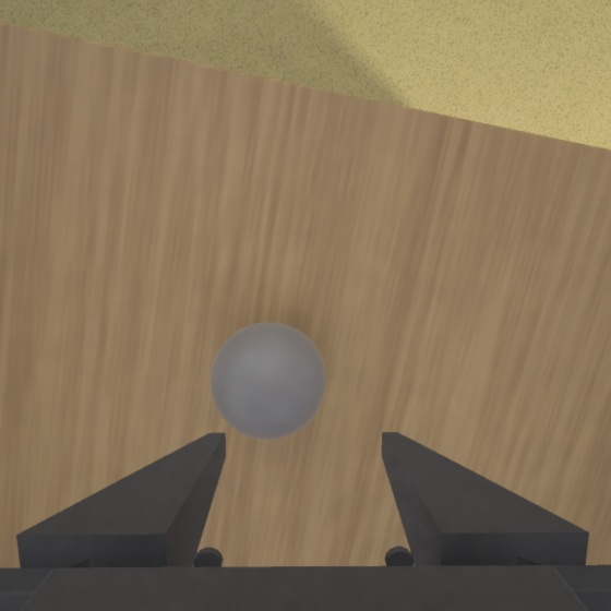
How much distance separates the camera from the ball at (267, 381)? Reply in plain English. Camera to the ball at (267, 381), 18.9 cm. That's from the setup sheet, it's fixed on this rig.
18.9 cm, as you mentioned.

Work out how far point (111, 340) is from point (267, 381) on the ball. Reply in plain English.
Straight line: 12.7 cm.

